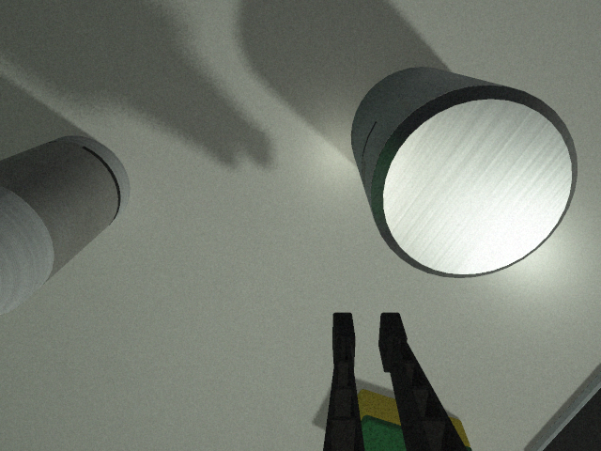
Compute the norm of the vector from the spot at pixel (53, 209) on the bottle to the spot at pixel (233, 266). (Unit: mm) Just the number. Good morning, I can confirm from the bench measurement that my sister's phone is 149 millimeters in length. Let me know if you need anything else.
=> 123
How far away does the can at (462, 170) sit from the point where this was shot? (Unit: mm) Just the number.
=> 153
